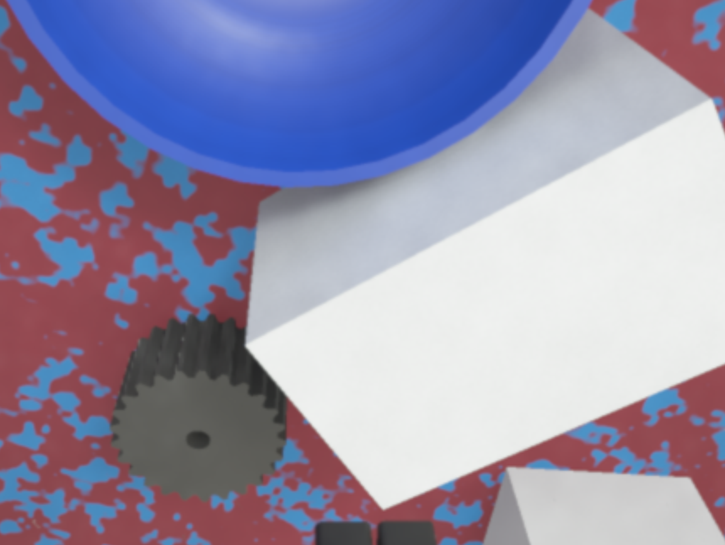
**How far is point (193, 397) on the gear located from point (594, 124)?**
10.6 centimetres

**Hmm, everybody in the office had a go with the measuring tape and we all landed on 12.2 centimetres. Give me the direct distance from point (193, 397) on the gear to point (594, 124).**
12.2 centimetres

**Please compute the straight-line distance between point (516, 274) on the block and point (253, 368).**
9.5 centimetres

